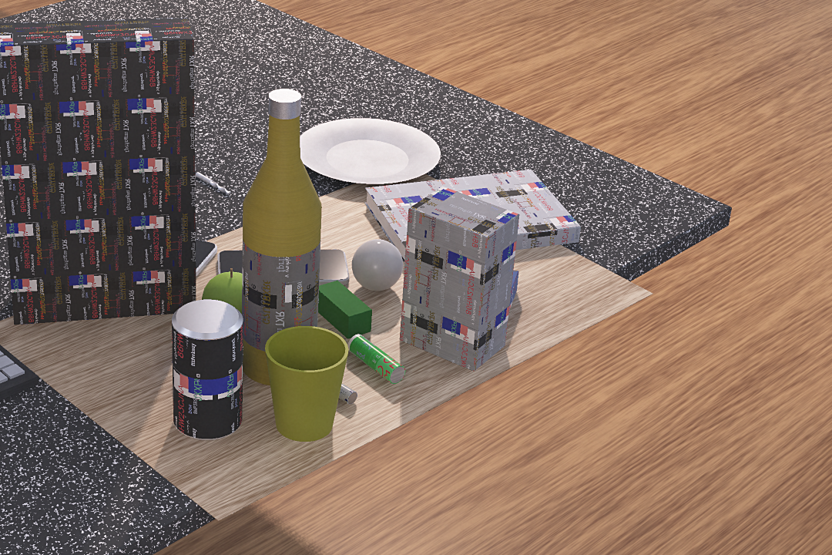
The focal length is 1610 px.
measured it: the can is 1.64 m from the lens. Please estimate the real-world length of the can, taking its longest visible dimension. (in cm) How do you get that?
Distance: about 164.0 cm (from the question)
Edge pixels: (207, 300), (207, 440)
Size in pixels = 440 - 300 = 140 px
Actual size = distance * size in pixels / focal length = 164.0 * 140 / 1610 = 14.3 cm
